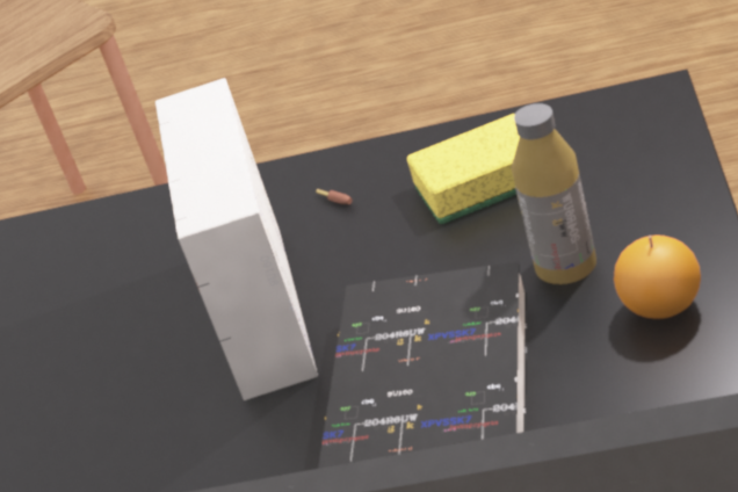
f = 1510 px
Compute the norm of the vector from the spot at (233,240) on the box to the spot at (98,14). approx 48.9 in
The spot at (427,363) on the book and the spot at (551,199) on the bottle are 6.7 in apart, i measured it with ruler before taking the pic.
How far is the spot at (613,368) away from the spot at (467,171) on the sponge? I get 10.8 in.
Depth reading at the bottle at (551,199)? It's 48.6 in away.
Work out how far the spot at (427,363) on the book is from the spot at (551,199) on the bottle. 6.7 in
